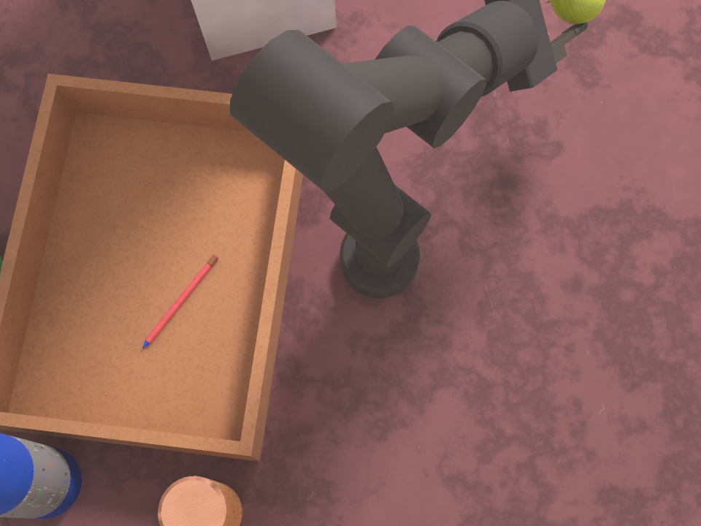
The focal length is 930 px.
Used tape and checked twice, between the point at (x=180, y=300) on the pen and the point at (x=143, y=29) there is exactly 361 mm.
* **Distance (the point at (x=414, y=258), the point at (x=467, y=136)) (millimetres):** 183
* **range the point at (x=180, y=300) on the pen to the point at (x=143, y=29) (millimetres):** 361
